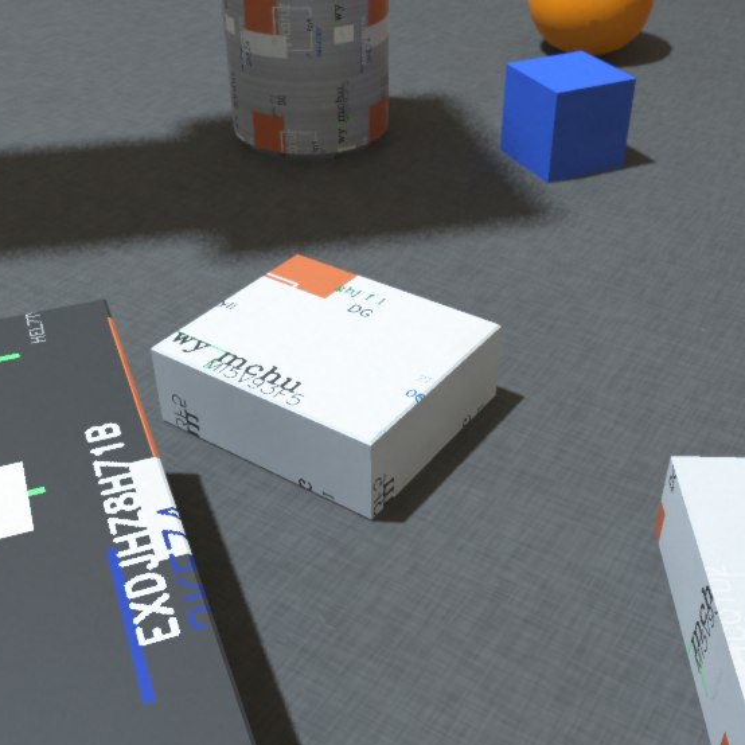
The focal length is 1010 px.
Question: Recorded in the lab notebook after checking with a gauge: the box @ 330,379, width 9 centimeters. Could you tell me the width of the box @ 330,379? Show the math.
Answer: True span ≈ 9.0 cm (as stated)
Answer: 9.0 cm
